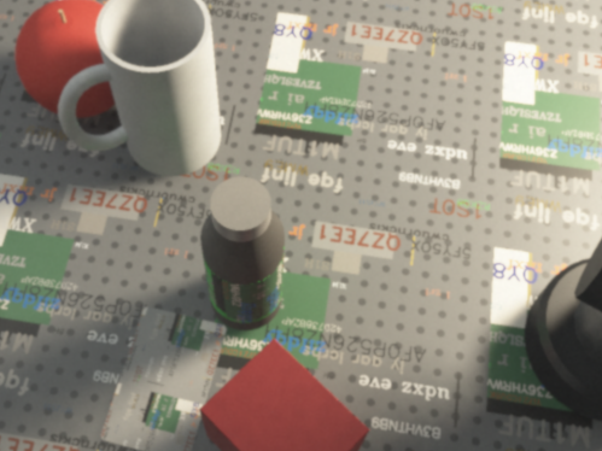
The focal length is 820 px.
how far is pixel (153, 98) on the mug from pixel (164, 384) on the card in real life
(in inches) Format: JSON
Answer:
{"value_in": 6.7}
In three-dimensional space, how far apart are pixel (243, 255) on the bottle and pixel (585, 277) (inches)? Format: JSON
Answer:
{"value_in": 6.8}
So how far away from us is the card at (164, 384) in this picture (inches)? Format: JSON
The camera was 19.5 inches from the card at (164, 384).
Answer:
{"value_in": 19.5}
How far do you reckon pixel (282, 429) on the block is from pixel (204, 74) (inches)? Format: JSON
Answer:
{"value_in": 8.4}
